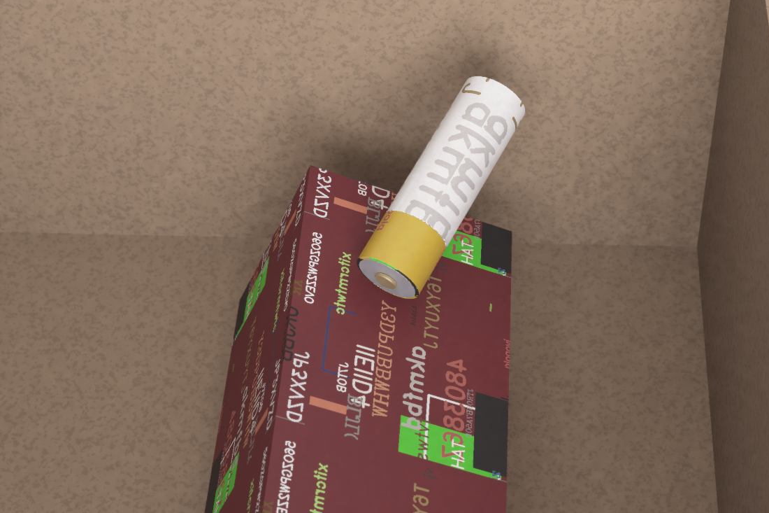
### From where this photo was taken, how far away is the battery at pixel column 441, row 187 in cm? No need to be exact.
~51 centimetres

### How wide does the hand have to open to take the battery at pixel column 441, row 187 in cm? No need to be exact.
~2 centimetres

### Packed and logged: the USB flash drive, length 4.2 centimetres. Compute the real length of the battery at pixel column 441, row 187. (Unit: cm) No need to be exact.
~7 centimetres

